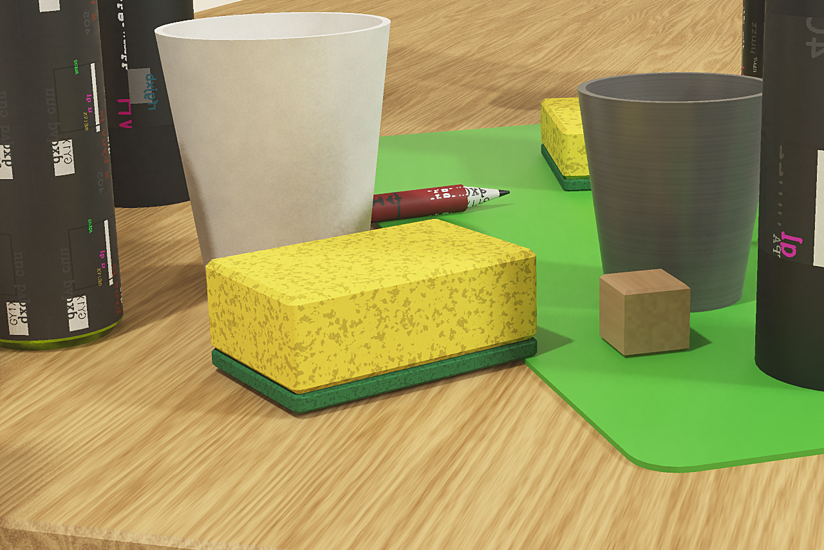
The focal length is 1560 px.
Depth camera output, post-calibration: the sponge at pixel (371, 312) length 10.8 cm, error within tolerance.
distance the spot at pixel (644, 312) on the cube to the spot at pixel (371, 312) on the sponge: 9.5 cm
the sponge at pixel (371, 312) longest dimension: 10.8 cm
